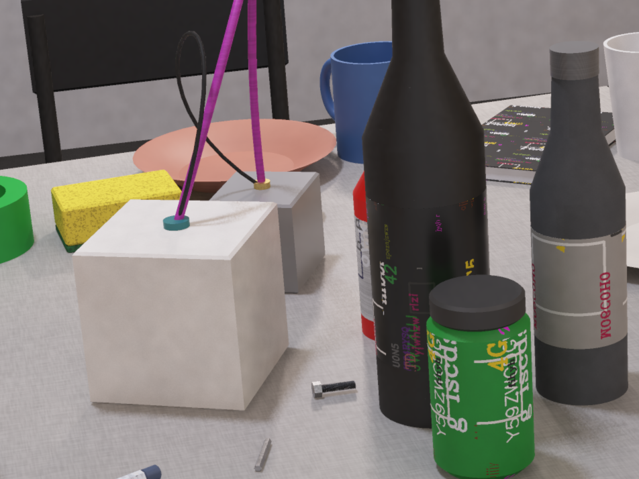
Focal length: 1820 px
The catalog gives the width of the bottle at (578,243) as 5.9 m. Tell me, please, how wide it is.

That 5.9 m doesn't fit this picture. I'd estimate 5.9cm.

